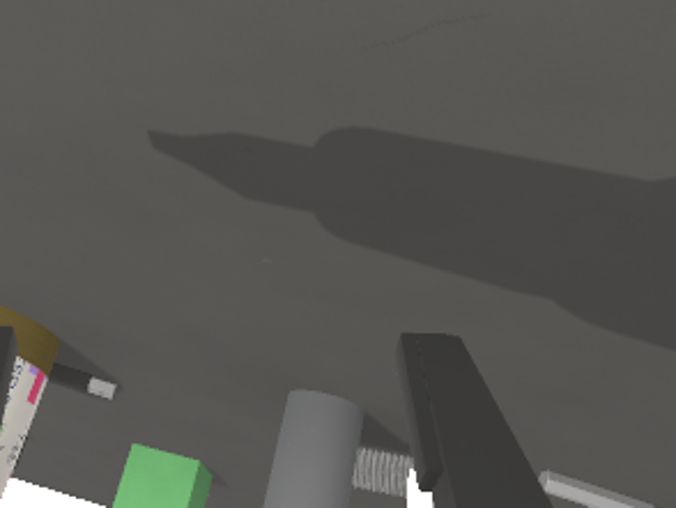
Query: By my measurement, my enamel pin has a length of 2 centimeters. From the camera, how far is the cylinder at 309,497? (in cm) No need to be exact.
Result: ~28 centimeters.
